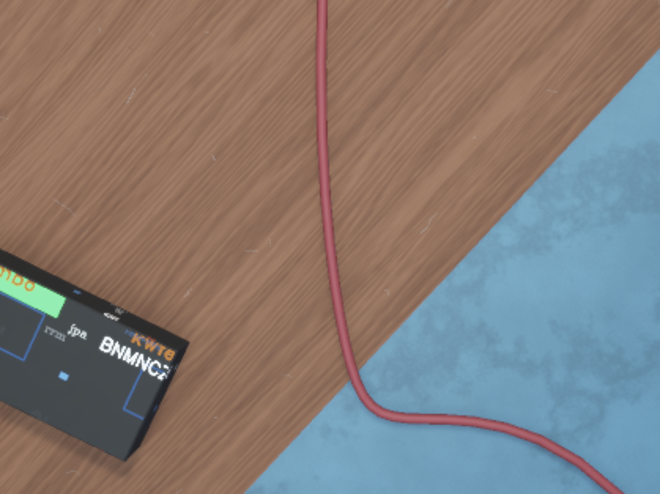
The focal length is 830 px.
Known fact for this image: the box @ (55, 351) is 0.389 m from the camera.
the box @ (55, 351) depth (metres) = 0.389
